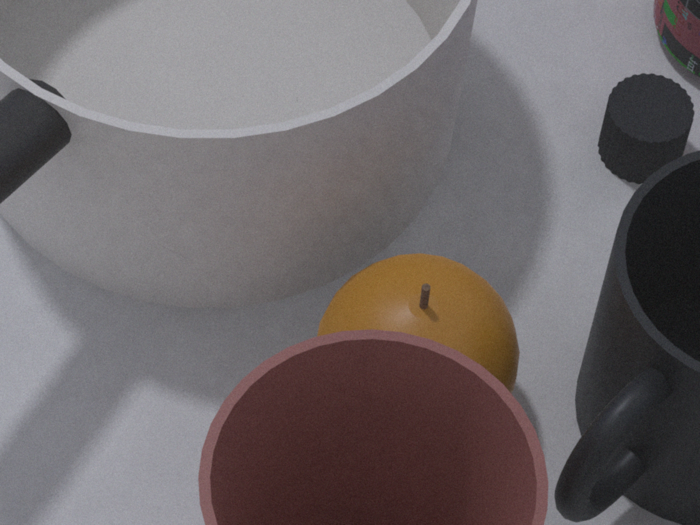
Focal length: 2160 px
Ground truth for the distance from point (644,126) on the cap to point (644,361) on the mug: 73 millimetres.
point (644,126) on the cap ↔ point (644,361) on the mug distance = 73 millimetres.
